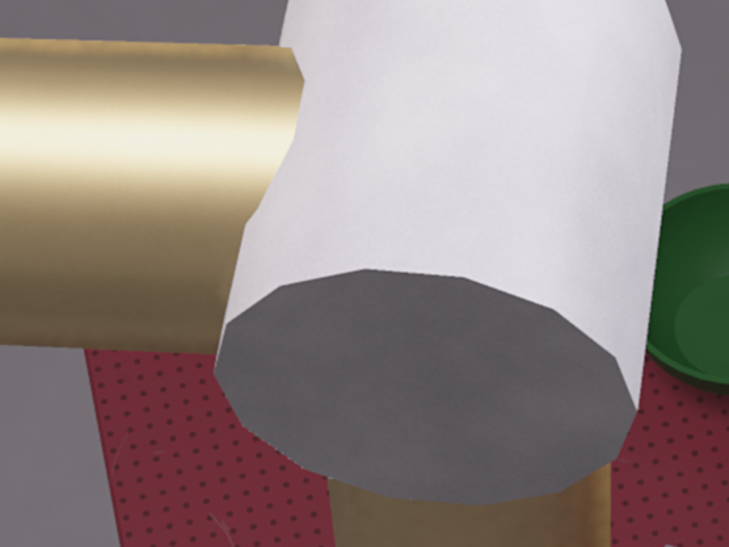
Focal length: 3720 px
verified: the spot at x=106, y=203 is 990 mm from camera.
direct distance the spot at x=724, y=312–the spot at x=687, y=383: 69 mm.
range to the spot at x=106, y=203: 990 mm.
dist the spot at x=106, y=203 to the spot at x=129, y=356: 946 mm.
